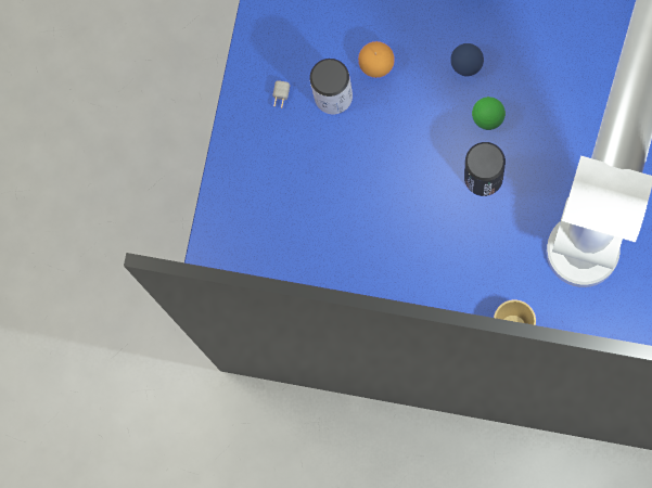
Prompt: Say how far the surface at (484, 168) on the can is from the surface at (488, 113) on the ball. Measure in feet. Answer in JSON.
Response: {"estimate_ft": 0.4}

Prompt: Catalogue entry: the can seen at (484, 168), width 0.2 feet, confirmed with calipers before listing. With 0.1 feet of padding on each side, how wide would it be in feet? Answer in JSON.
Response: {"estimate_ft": 0.4}

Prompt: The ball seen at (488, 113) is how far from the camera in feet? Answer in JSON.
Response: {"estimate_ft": 9.7}

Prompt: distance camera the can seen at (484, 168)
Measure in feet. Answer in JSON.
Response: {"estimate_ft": 9.4}

